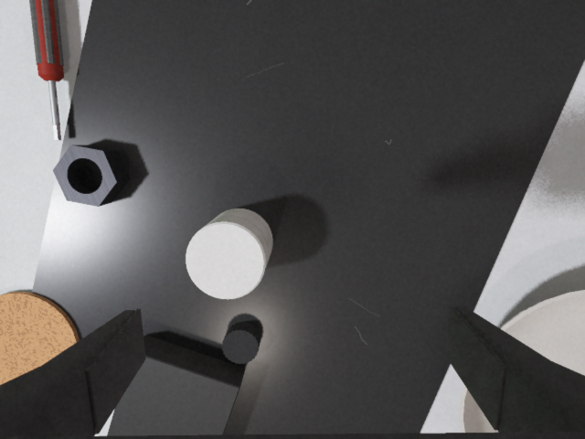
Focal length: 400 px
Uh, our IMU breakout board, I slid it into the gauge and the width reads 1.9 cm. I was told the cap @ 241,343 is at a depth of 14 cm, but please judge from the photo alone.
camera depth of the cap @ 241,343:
30 cm
